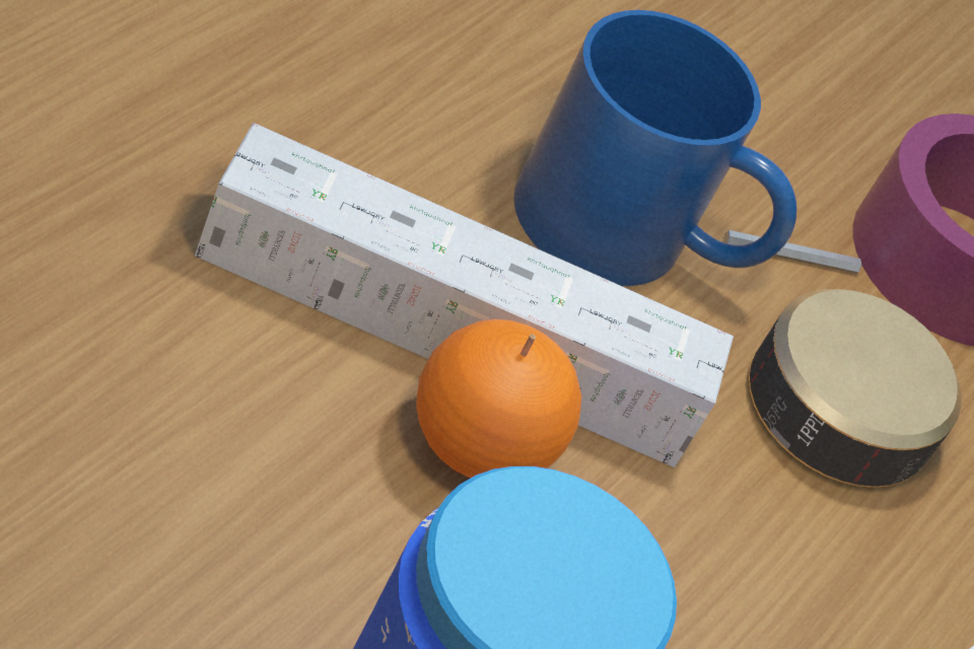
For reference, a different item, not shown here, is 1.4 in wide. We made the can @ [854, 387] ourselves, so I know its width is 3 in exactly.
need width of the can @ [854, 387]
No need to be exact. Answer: 3 in
